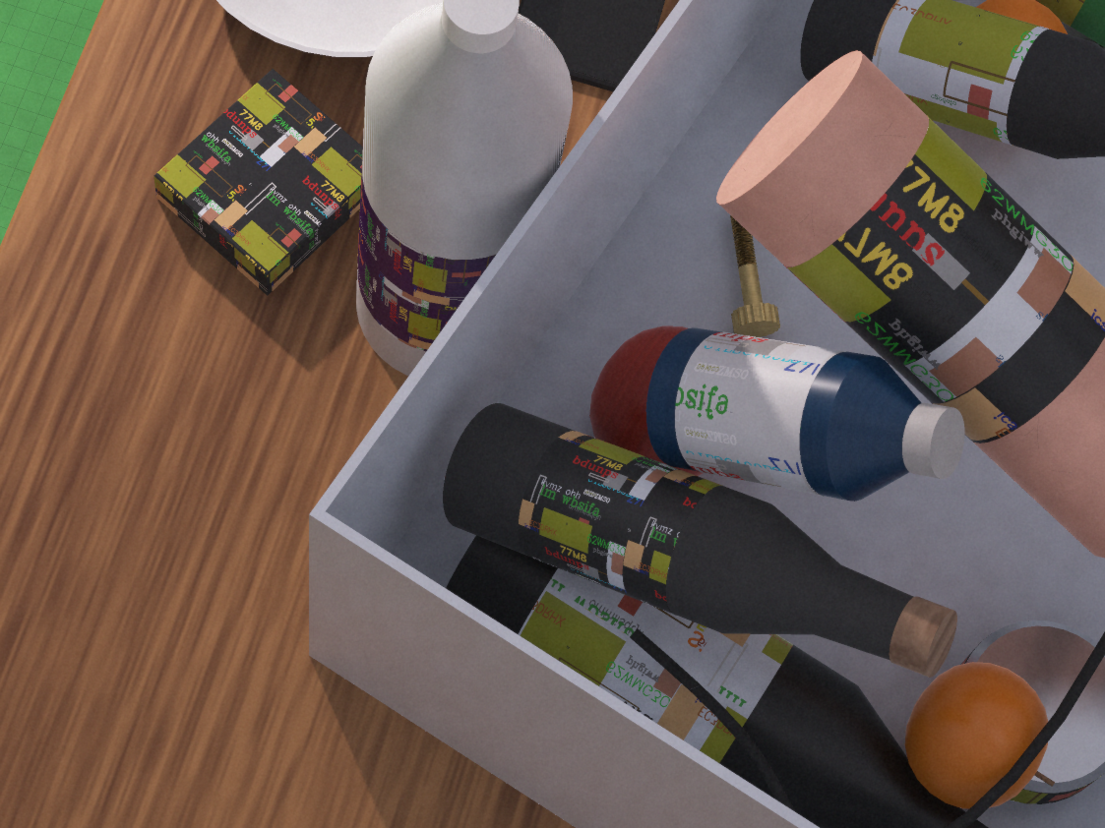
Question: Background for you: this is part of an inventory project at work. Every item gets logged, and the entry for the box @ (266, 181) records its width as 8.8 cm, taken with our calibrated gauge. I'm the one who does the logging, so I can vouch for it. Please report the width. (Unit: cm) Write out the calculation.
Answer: Physical size ≈ 8.8 cm (as stated)
So the width is 8.8 cm.
